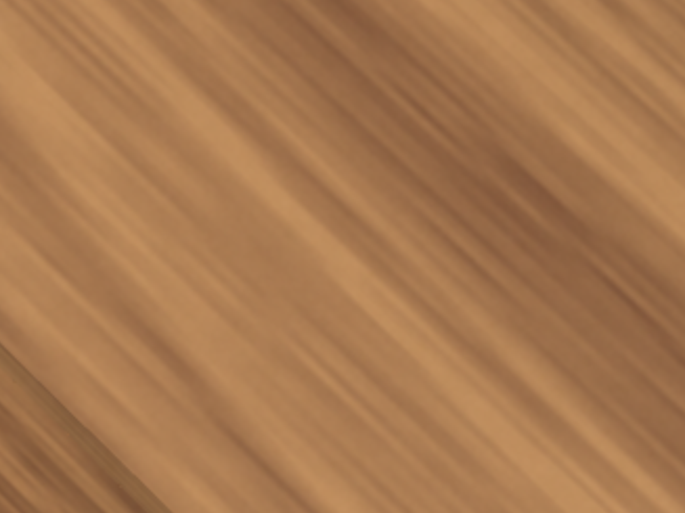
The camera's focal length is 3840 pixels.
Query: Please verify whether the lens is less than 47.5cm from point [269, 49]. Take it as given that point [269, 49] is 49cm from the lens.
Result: No.
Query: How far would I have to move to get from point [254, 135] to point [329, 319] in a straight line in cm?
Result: 2.7cm.
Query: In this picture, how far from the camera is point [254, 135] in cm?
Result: 48.5cm.
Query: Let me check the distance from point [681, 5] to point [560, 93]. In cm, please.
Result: 2.1cm.
